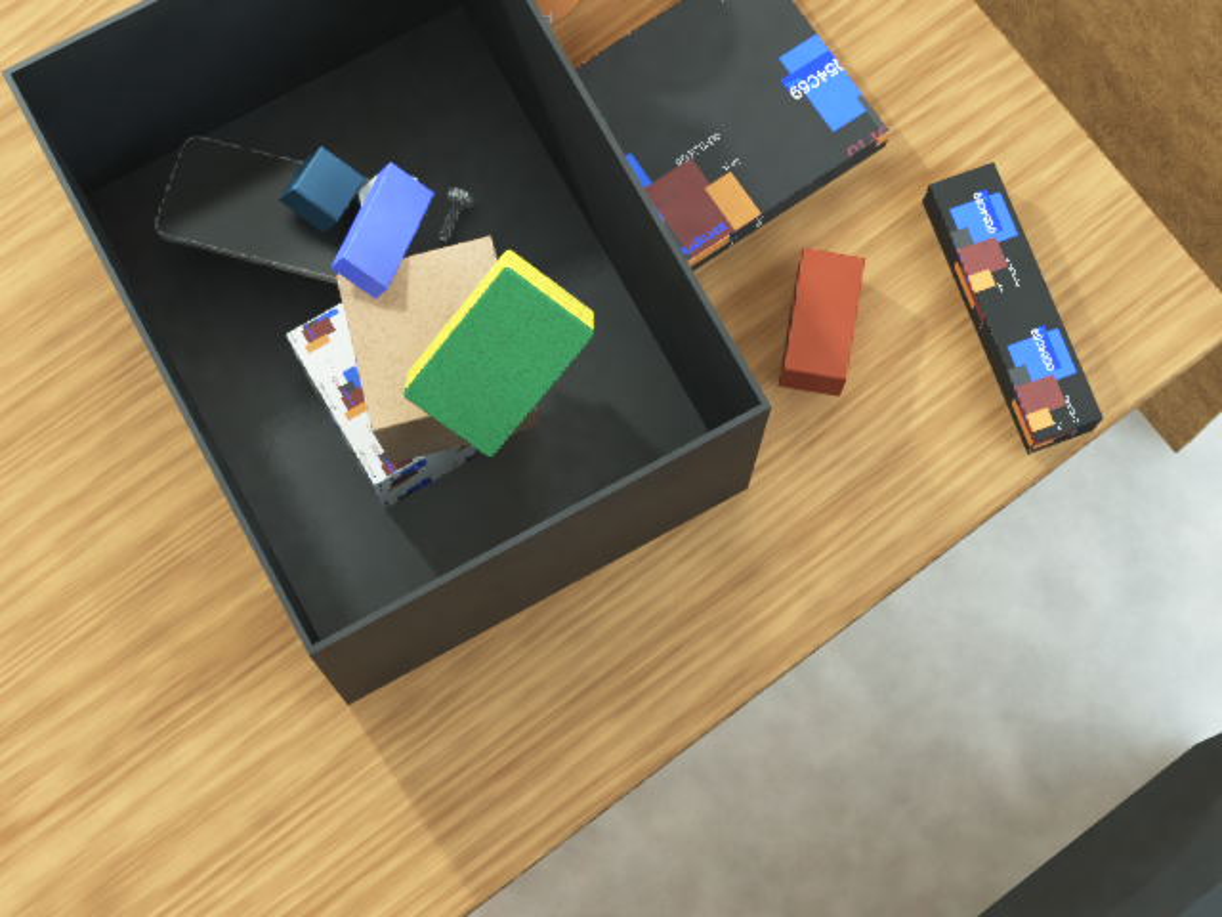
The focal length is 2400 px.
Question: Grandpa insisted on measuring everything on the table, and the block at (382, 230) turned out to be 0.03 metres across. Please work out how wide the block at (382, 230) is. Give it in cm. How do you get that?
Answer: True size = 3.0 cm, as given
So the width is 3.0 cm.
